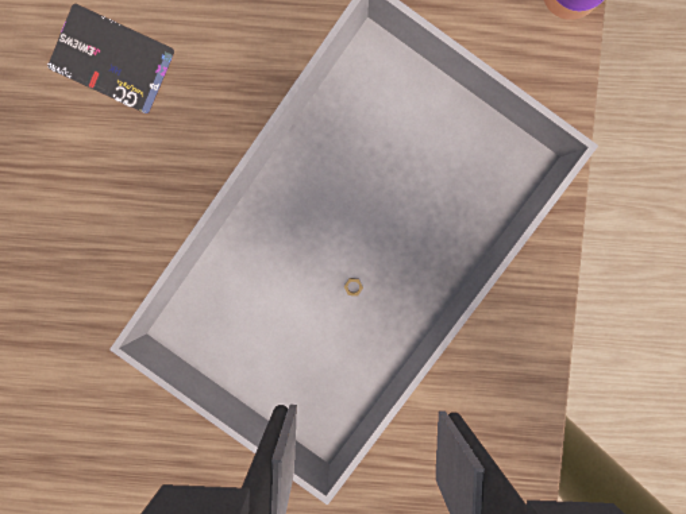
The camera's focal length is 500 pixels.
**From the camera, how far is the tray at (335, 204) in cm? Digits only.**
38

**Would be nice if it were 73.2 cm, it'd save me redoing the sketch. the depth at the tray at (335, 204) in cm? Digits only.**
38

